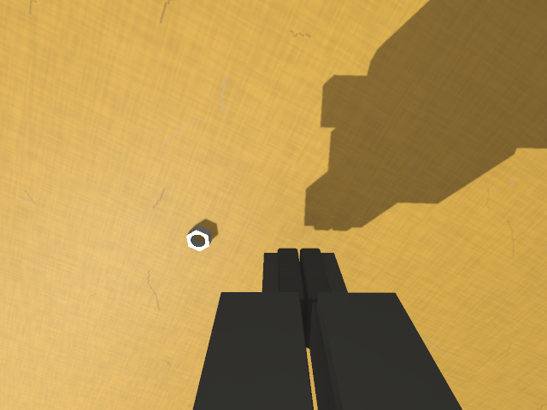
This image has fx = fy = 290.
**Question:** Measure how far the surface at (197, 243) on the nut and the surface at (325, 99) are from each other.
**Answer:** Roughly 3.3 in in a straight line.

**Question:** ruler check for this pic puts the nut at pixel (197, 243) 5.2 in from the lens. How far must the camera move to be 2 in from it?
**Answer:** That would be 3.2 in.

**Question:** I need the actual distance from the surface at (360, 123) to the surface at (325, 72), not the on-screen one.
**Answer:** I get 0.9 in.

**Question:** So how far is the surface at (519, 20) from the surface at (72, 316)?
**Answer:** I get 9.3 in.

